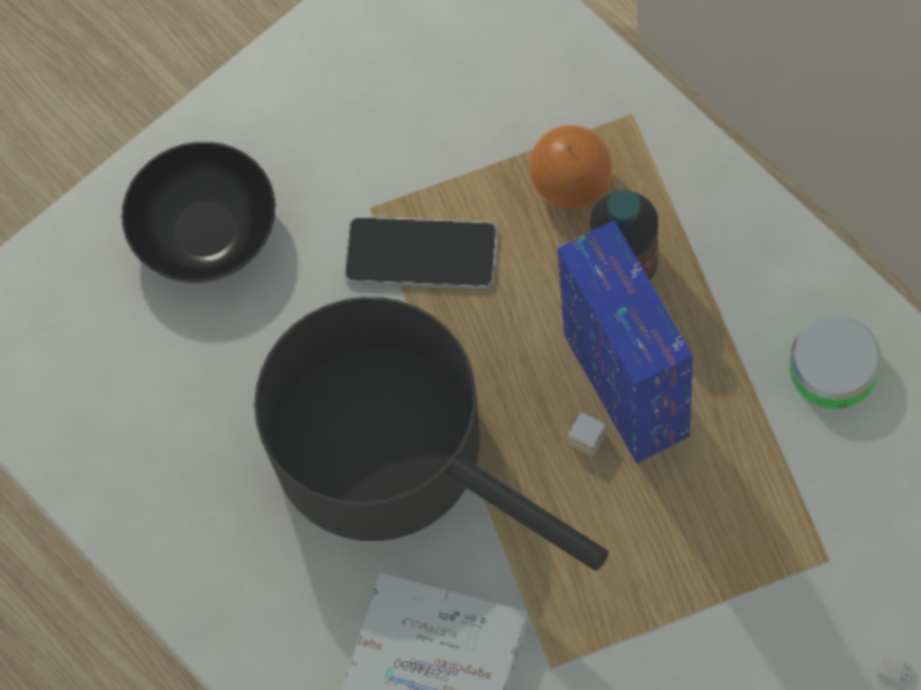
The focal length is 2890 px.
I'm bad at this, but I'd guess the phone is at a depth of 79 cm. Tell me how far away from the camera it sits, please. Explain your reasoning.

Actual size ≈ 6.8 cm
Endpoints: (419, 287), (422, 220)
Apparent size = √((422 − 419)² + (287 − 220)²) = 67 px
Depth = focal length × actual size ÷ apparent size = 2890 × 6.8 ÷ 67 = 293.3 cm
